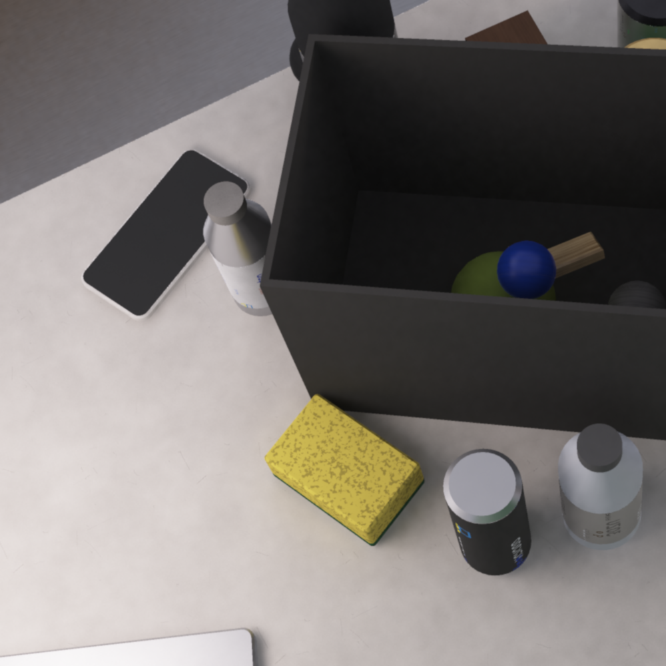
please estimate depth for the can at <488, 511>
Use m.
1.083 meters
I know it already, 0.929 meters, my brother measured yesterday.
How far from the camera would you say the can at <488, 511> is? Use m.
0.929 meters
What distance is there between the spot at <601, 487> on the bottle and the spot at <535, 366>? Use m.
0.083 meters
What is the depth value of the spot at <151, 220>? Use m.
1.171 meters
